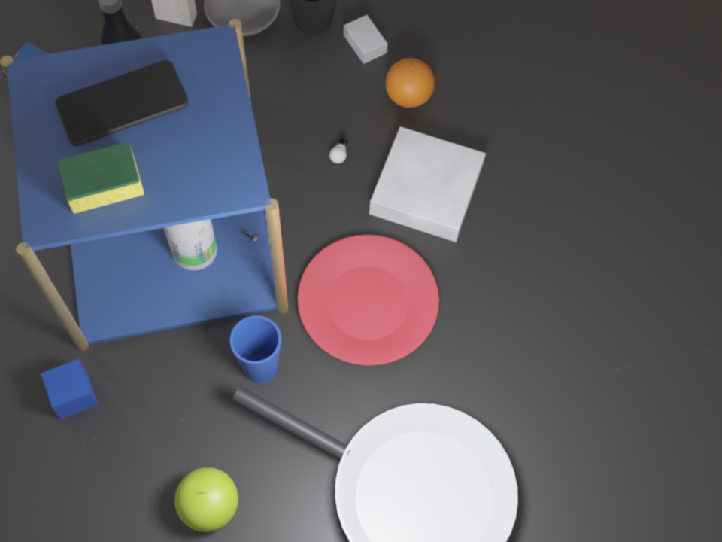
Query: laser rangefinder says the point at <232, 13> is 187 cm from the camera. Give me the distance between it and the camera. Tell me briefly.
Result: It's 187 cm away.
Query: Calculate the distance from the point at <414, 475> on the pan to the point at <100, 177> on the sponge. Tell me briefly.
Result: Straight line: 62 cm.
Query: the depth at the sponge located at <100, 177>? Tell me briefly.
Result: It's 130 cm away.
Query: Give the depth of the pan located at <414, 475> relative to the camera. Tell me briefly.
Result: The depth is 153 cm.
